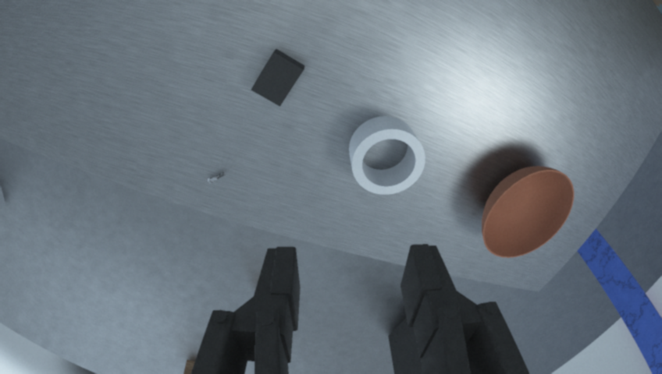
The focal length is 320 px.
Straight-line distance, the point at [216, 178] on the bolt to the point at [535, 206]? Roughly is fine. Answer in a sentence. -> Measured in 3D, the distance from the point at [216, 178] on the bolt to the point at [535, 206] is 0.59 metres.
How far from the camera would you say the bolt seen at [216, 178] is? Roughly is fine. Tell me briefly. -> The bolt seen at [216, 178] sits 0.49 metres from the camera.
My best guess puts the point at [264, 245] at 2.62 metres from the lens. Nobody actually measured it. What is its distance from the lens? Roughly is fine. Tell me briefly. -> The point at [264, 245] sits 1.63 metres from the camera.
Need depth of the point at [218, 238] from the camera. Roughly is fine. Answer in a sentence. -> Measured from the camera, the point at [218, 238] is 1.6 metres away.
